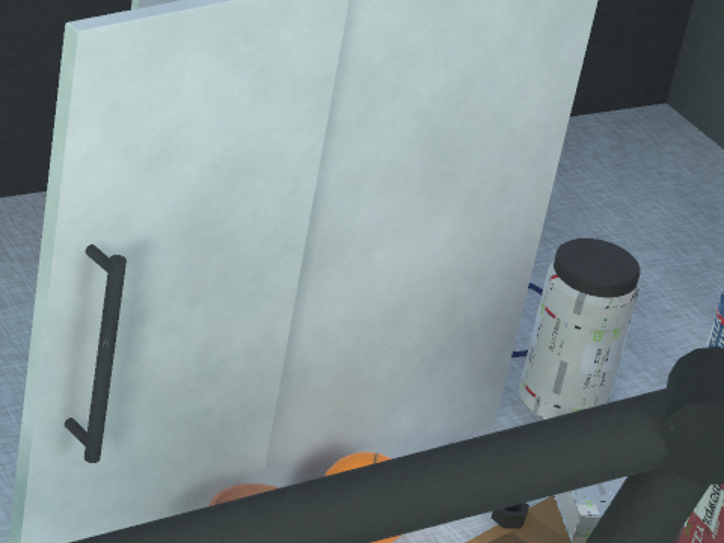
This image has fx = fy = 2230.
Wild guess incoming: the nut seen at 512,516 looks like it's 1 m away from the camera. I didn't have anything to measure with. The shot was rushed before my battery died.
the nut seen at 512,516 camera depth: 1.77 m
